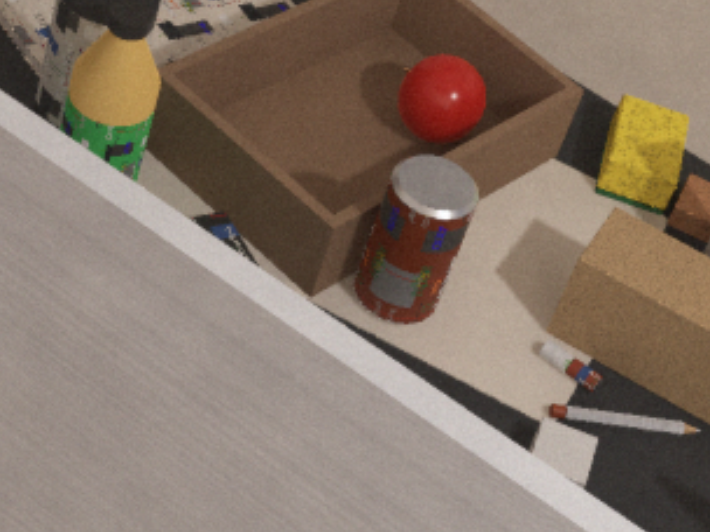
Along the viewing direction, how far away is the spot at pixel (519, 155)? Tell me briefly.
Looks like 1795 millimetres.
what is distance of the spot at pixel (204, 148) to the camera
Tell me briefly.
About 1688 millimetres.
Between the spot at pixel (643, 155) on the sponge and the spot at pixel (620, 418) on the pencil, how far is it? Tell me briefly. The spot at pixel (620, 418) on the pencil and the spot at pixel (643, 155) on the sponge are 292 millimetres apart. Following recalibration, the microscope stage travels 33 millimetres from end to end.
It comes to 292 millimetres.
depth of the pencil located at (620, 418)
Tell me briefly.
1775 millimetres from the camera.
